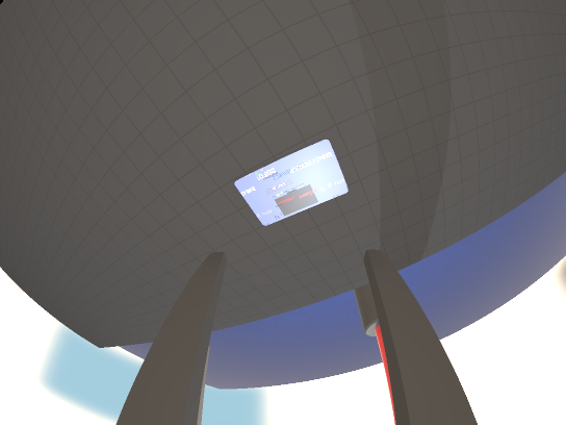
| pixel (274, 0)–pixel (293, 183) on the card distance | 14.7 centimeters |
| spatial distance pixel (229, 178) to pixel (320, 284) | 17.5 centimeters |
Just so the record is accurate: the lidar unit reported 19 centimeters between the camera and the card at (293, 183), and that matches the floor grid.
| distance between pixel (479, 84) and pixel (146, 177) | 31.7 centimeters |
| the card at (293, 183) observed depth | 19 centimeters |
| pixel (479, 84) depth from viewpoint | 12.7 centimeters |
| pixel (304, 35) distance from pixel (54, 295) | 68.7 centimeters |
